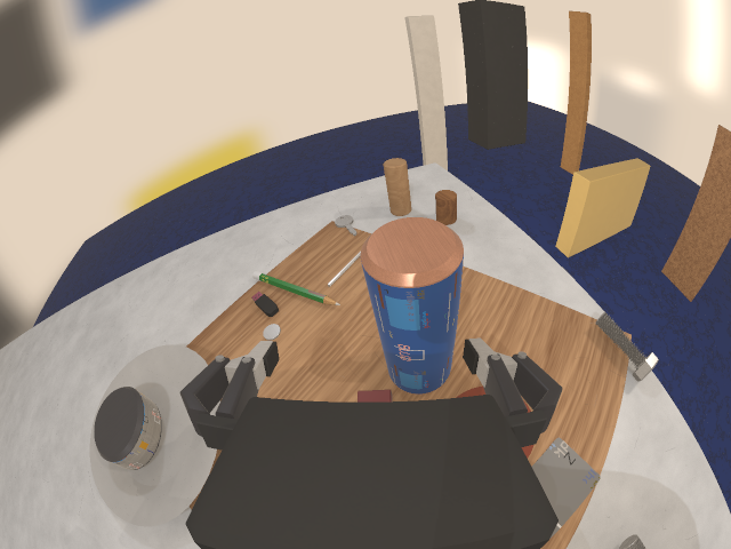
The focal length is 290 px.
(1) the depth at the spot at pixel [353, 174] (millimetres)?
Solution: 2692 mm.
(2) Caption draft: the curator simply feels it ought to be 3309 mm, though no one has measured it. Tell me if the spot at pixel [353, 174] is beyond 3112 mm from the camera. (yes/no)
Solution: No.
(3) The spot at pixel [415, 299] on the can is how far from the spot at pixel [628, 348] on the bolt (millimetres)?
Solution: 222 mm.
